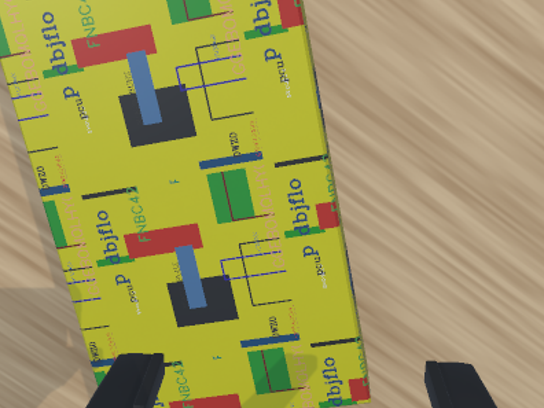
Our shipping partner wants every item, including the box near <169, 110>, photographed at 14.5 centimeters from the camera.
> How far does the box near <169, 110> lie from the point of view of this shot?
Roughly 16.1 centimeters
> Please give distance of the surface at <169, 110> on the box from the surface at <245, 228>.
Roughly 3.7 centimeters
